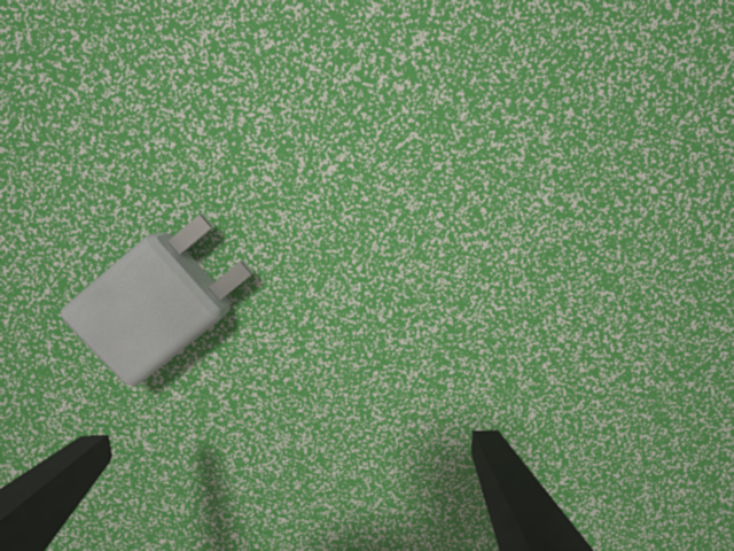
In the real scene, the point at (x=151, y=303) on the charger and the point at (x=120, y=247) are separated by 1.2 inches, point to point.
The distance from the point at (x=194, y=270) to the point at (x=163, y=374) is 2 inches.
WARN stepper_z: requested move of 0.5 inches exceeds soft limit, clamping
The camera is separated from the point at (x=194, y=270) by 6.9 inches.
